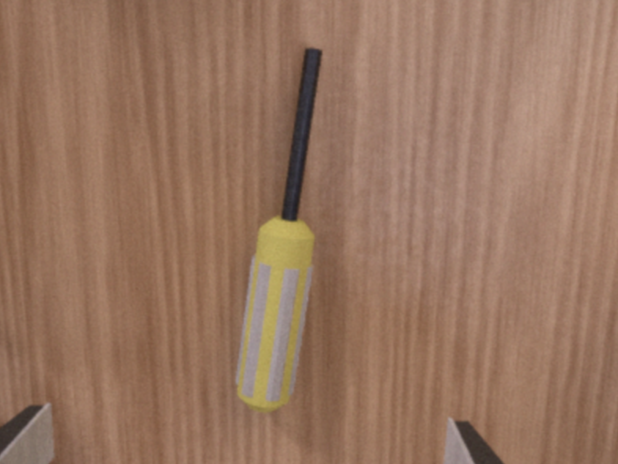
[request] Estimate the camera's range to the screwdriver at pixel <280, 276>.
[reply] 13.5 cm
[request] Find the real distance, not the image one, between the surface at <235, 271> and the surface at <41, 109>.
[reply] 6 cm
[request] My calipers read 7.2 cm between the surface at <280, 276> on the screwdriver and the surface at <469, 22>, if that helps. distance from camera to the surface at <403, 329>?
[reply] 15.2 cm
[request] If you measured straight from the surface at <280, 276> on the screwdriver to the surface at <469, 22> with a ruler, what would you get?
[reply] 7.2 cm
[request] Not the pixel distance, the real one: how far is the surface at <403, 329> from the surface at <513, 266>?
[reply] 3.1 cm
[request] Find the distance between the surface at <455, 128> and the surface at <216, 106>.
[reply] 5.7 cm
